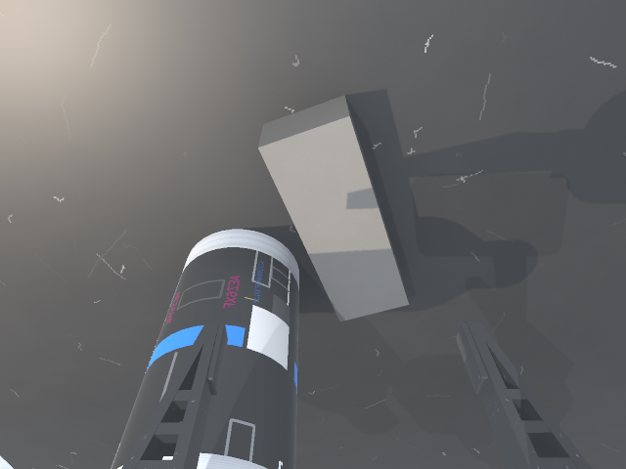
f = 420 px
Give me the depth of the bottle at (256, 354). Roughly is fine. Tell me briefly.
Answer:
The bottle at (256, 354) has a depth from the camera of 16 cm.
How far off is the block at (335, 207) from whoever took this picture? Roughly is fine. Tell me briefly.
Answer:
Measured from the camera, the block at (335, 207) is 18 cm away.
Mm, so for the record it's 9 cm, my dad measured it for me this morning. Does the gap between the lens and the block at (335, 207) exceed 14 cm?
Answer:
No
